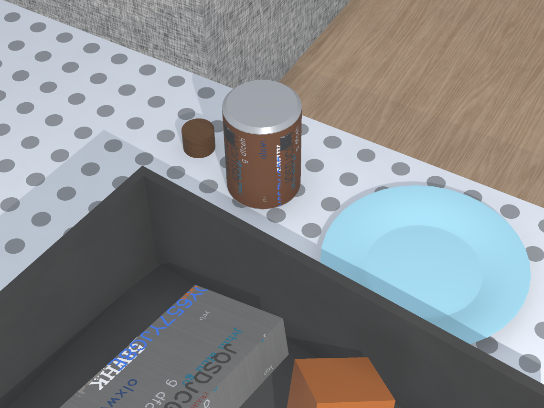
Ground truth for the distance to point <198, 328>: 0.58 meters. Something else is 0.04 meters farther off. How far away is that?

It works out to 0.62 meters.

